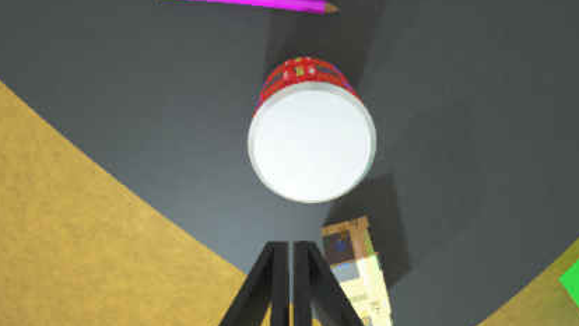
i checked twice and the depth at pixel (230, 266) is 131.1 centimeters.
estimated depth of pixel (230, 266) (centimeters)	131.1
